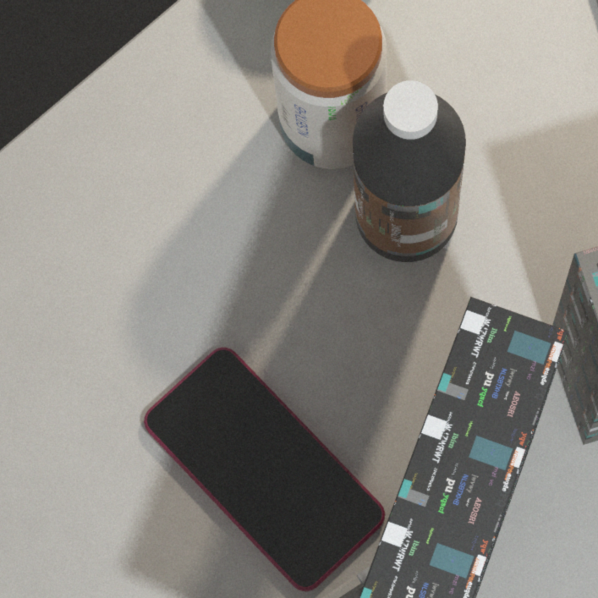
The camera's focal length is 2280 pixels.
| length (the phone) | 154 mm |
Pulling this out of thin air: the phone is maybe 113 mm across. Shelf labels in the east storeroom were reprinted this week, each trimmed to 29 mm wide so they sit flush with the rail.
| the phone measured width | 74 mm |
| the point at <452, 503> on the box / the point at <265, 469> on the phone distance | 301 mm |
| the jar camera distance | 1334 mm |
